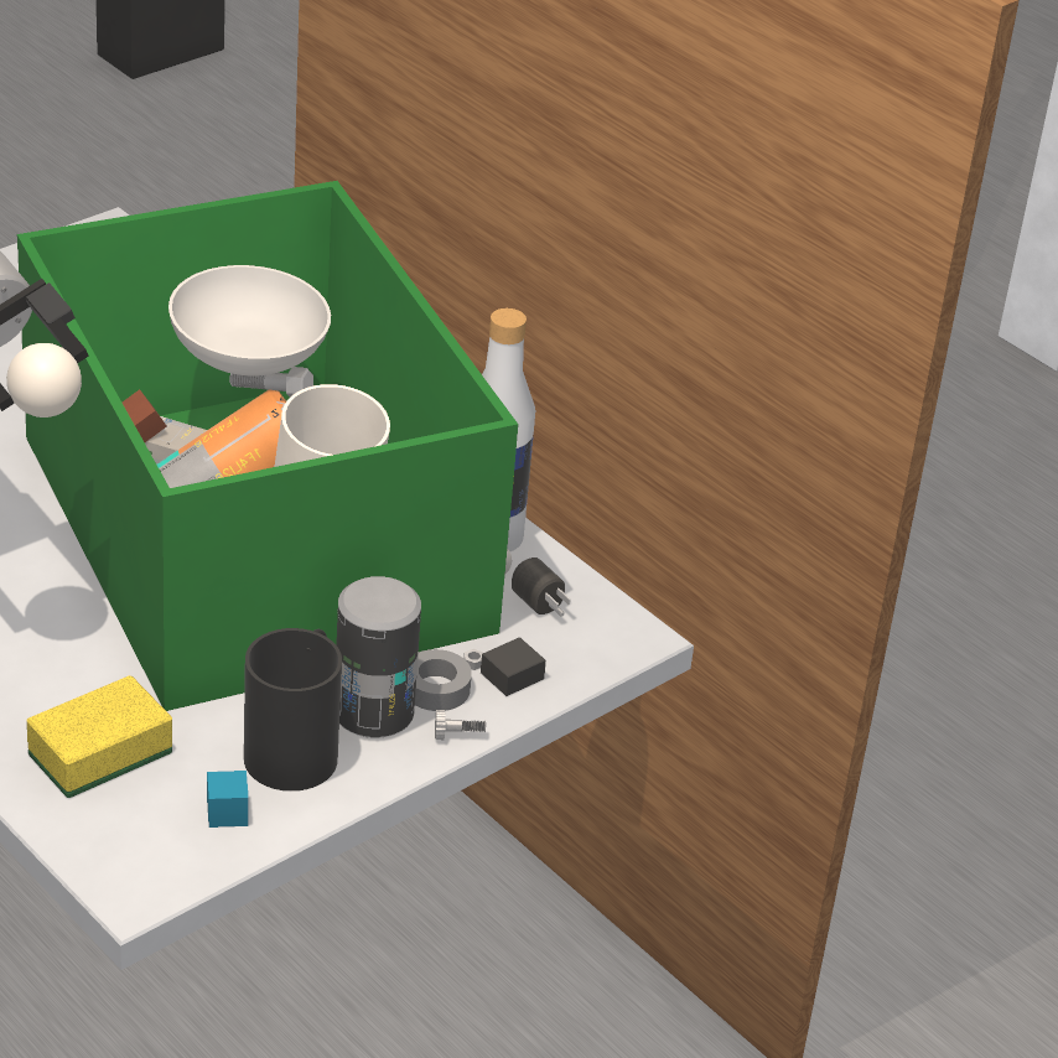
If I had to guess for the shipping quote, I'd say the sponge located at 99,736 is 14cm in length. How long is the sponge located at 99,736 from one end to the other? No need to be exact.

~11cm

